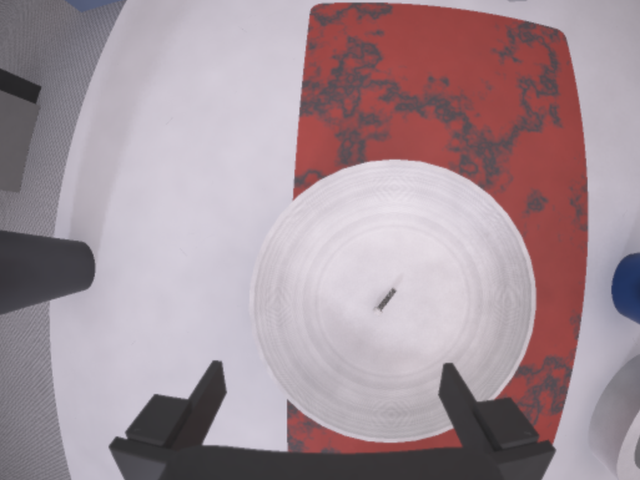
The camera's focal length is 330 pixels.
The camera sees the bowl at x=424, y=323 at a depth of 204 millimeters.
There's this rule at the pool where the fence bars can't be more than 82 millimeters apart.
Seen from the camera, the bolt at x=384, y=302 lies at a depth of 204 millimeters.
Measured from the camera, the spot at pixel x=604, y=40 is 182 millimeters away.
